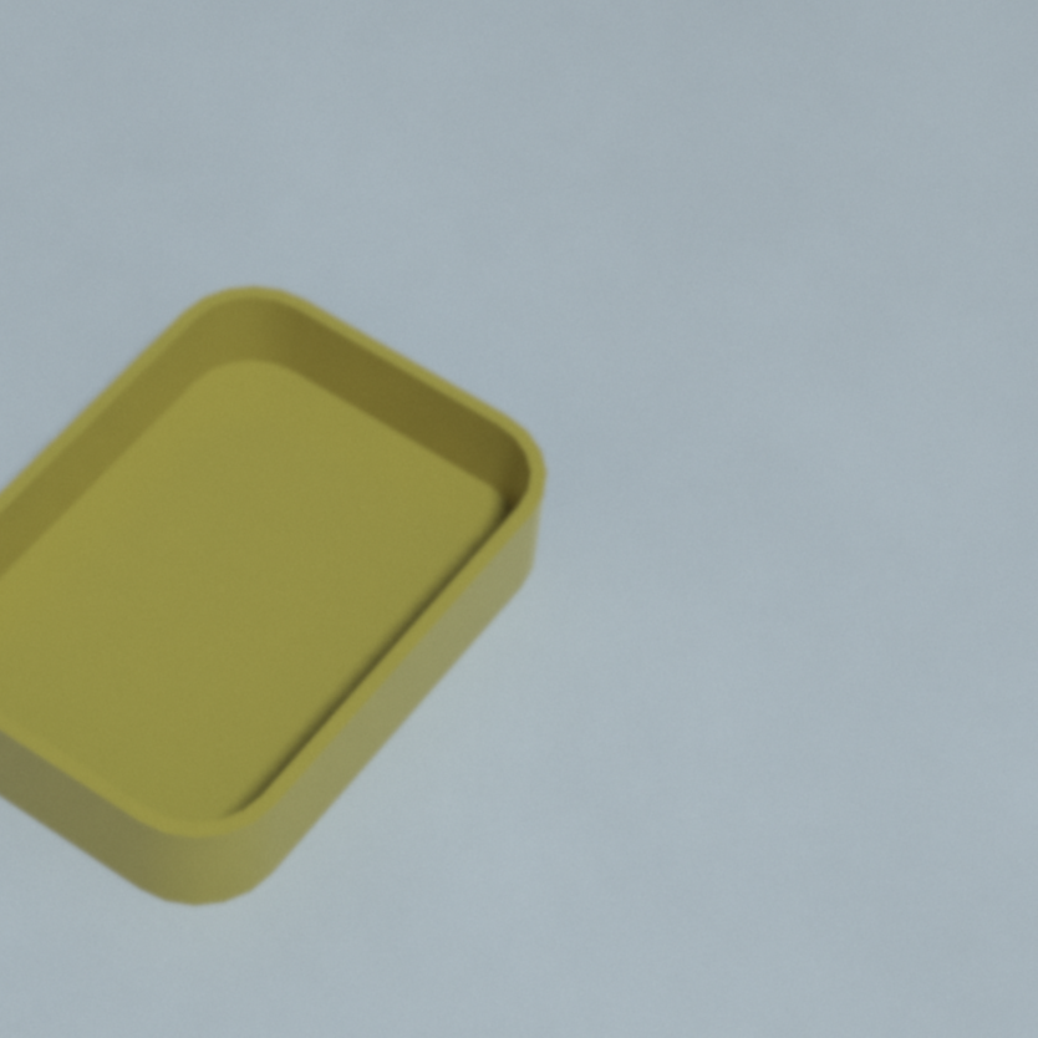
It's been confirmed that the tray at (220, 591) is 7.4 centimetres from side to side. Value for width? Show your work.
Physical size ~ 7.4 cm, as given
No estimate is needed, so the answer is 7.4 cm.
